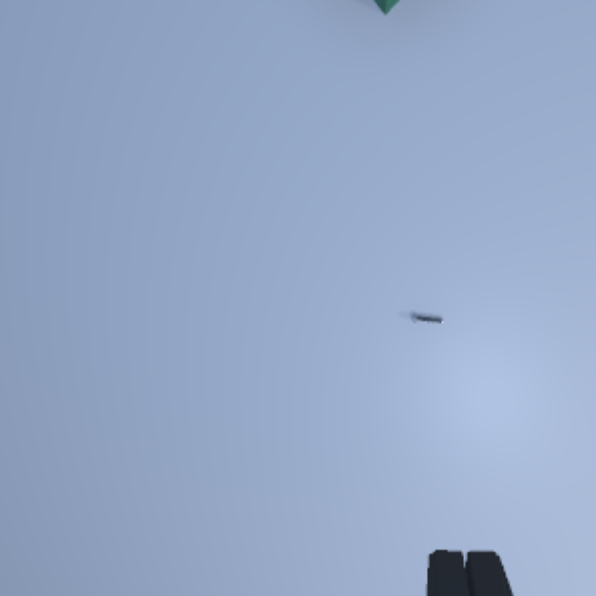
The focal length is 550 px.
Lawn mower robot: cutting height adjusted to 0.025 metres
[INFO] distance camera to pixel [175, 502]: 0.413 metres
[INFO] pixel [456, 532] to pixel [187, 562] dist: 0.216 metres
